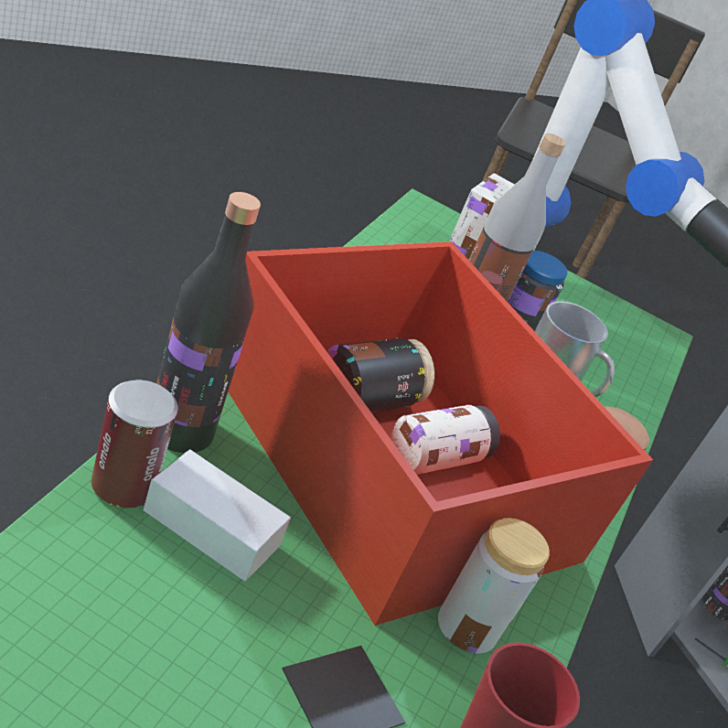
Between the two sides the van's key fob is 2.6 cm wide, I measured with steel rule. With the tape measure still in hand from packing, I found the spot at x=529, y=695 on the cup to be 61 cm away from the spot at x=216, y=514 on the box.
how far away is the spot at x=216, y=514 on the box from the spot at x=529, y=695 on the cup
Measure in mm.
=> 610 millimetres
